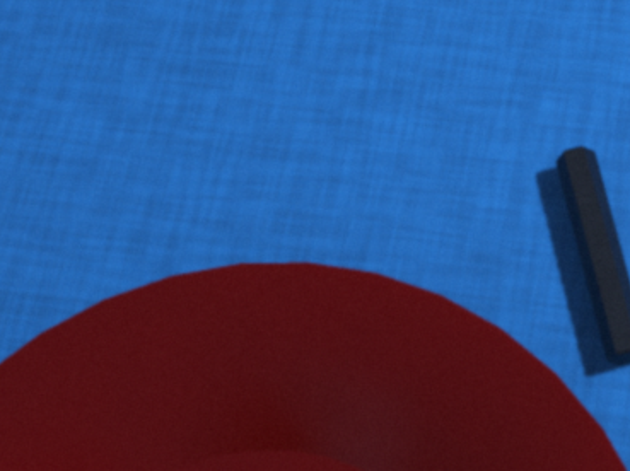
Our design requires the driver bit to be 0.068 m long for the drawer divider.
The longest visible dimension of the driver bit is 0.05 m.
